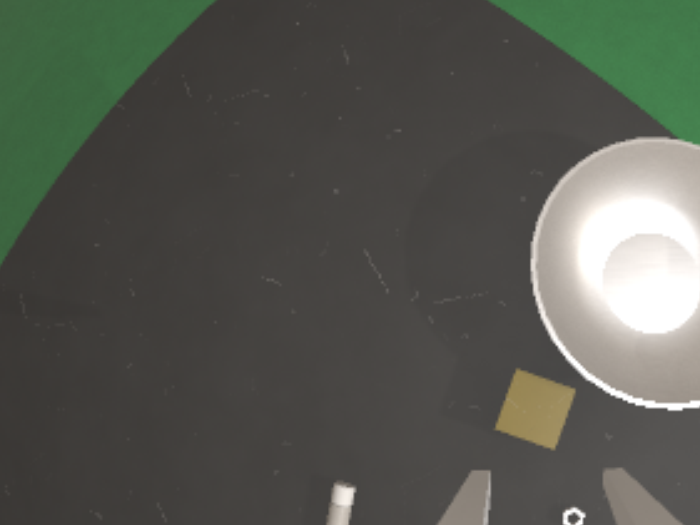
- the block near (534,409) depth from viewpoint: 30.6 centimeters
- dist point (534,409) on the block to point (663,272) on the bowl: 13 centimeters
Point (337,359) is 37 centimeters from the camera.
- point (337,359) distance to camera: 37 centimeters
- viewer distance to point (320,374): 37.1 centimeters
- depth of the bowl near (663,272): 31.4 centimeters
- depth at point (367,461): 34.8 centimeters
